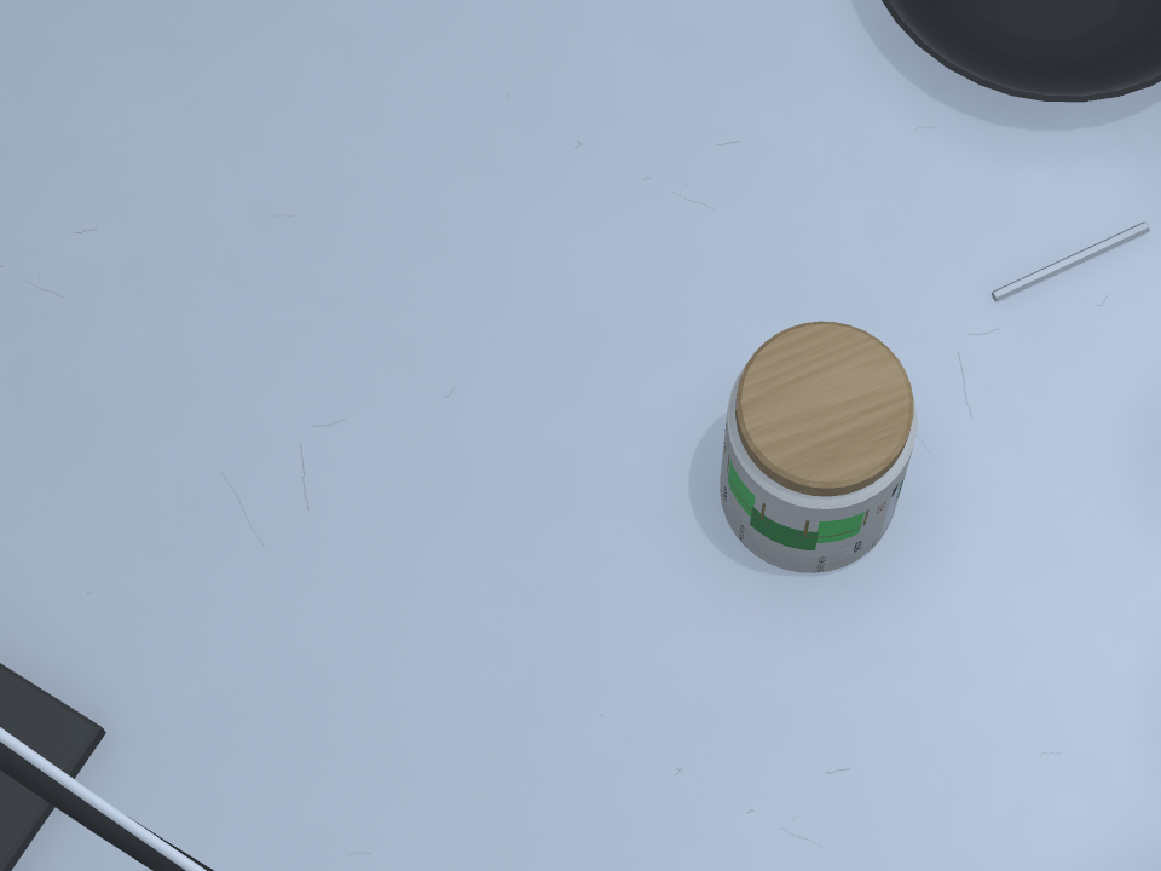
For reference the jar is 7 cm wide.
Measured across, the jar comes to 7 cm.
